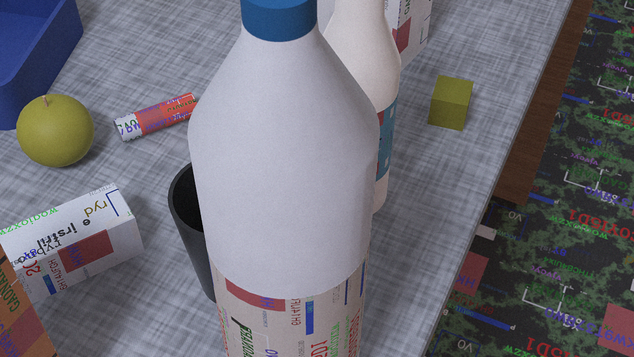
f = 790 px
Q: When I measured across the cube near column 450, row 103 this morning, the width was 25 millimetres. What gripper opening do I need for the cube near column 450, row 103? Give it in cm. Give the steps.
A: True size ≈ 2.5 cm (from the question)
There's nothing to calculate: the width is 2.5 cm.
